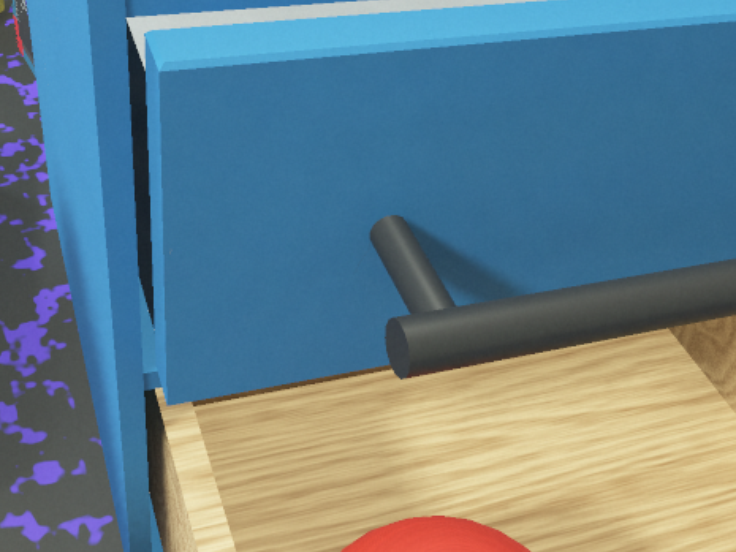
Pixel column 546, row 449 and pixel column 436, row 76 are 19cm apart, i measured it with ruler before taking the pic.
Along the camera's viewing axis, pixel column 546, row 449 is 33cm out.
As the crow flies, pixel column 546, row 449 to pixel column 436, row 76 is 19cm.
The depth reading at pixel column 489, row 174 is 19cm.
